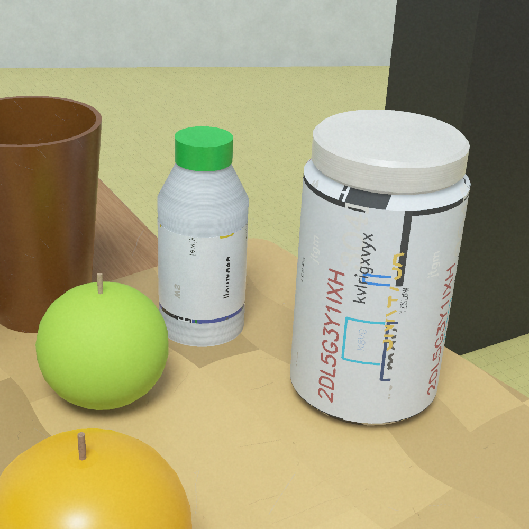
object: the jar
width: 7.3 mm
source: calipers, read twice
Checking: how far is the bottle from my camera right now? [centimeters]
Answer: That's 46.9 cm.
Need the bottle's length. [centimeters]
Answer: 11.9 cm, roughly.
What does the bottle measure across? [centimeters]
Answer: The bottle: about 4.7 cm.
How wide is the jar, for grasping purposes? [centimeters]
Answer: That 7.3 mm doesn't fit this picture. I'd estimate 7.3 cm.
